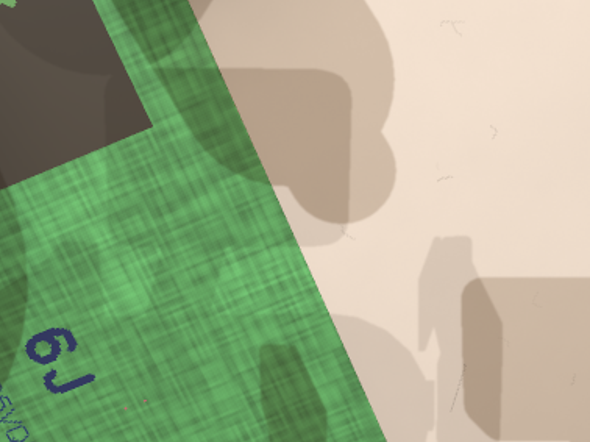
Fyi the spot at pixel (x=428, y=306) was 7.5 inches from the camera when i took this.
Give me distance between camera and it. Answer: 7.5 inches
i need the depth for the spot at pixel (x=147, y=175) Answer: ~7.2 inches
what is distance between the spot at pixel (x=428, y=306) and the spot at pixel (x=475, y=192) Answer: ~1.2 inches
